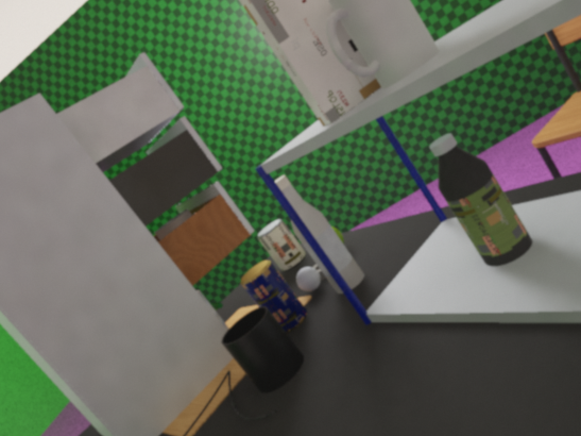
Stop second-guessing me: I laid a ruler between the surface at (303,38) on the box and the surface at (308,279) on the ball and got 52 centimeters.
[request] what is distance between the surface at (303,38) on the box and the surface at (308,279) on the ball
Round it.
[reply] 52 centimeters
